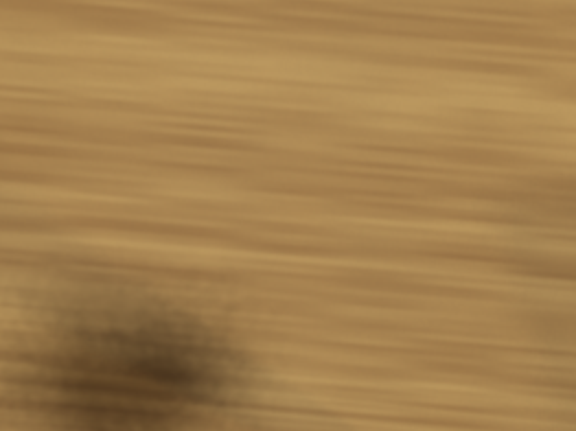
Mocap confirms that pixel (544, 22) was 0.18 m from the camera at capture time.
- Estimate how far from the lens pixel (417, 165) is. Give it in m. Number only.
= 0.17
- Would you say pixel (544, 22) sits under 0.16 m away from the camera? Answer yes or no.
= no
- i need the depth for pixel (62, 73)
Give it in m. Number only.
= 0.16
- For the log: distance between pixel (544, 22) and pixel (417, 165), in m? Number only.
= 0.05
